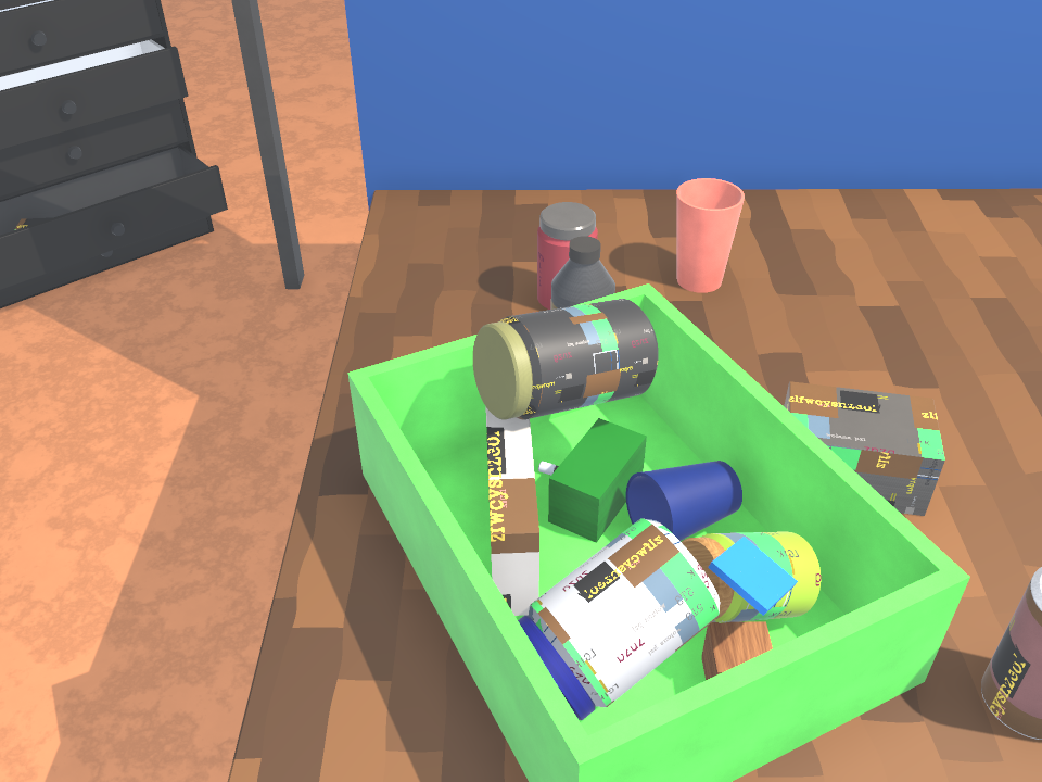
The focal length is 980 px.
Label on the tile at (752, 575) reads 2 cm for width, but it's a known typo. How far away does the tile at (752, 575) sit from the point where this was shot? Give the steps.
Actual span ≈ 4.9 cm
Endpoints: (725, 551), (780, 598)
Span in pixels = √((780 − 725)² + (598 − 551)²) = 72 px
Distance = focal length × actual span / span in pixels = 980 × 4.9 / 72 = 66.7 cm
